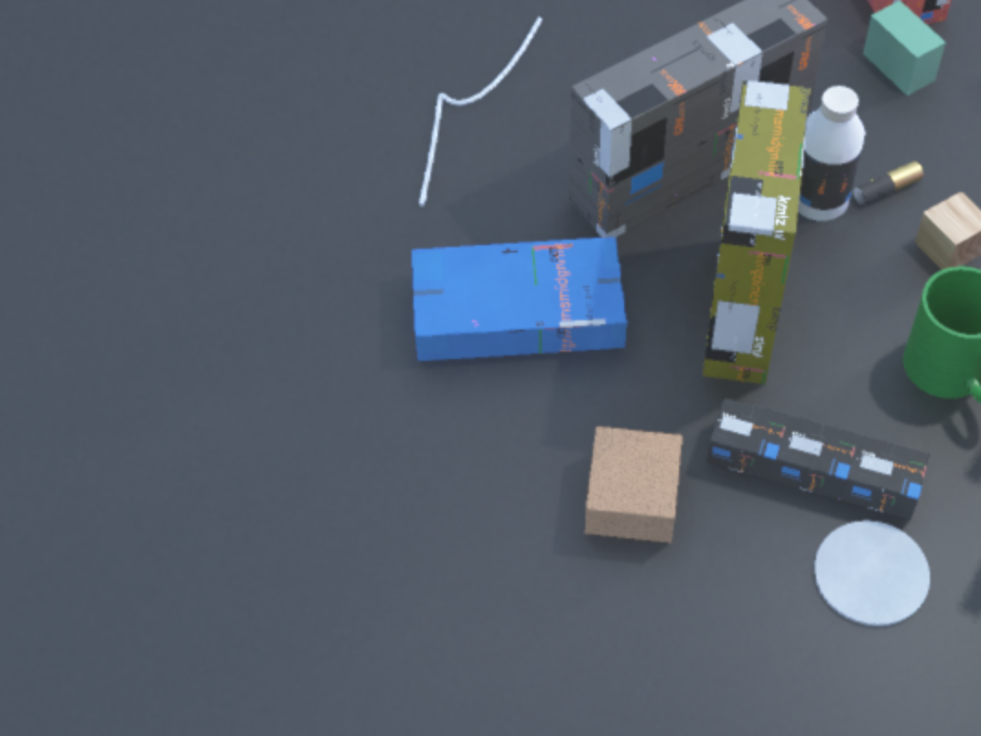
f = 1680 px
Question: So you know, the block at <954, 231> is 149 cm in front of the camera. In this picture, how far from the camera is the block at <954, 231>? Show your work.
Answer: Depth ≈ 149.0 cm, as given
So the depth is 149.0 cm.
